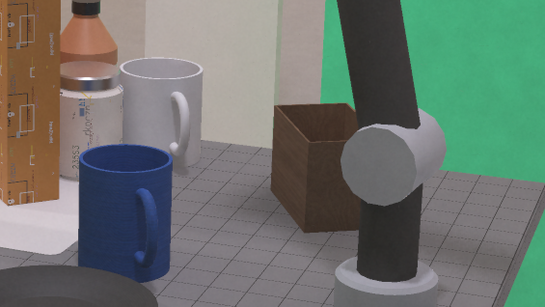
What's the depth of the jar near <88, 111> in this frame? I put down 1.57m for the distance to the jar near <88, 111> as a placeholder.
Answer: 1.75m.
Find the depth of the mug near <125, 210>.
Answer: 1.51m.
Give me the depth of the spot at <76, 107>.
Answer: 1.75m.
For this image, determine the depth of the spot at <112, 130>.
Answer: 1.77m.
